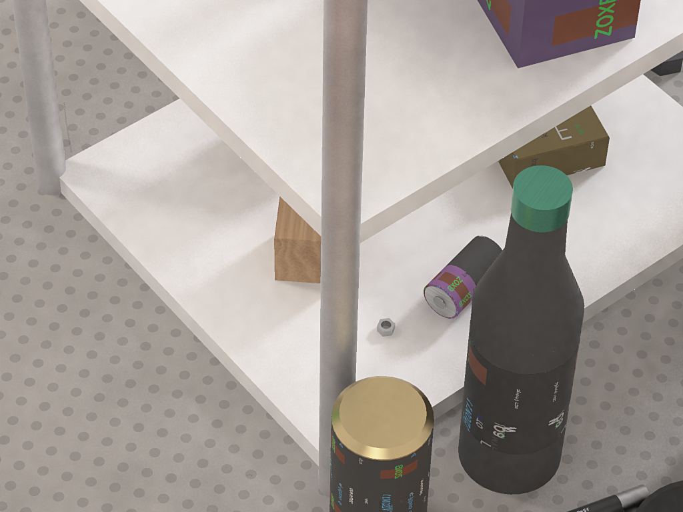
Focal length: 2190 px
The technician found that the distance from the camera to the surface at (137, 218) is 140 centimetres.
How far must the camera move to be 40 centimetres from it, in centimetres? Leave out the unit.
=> 100
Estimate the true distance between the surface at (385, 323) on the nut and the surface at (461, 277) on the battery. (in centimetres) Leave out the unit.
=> 5
